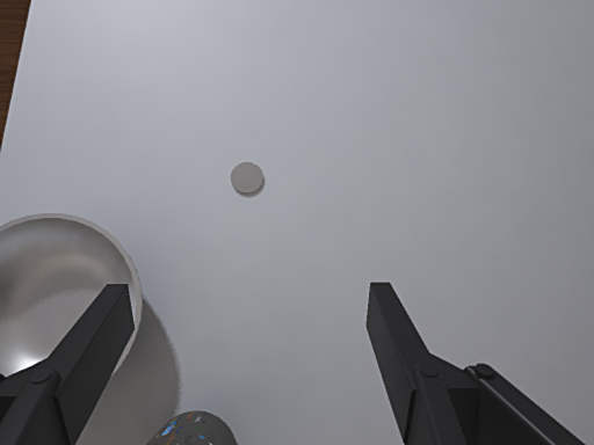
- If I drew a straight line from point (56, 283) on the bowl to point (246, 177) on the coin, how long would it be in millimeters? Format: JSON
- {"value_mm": 142}
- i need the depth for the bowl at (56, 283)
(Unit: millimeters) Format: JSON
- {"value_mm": 272}
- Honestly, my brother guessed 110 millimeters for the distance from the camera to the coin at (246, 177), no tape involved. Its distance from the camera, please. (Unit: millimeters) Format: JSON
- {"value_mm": 293}
